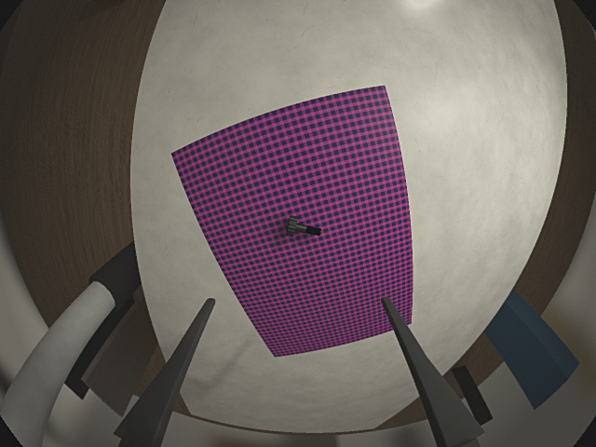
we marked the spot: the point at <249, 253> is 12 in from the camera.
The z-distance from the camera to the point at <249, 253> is 12 in.
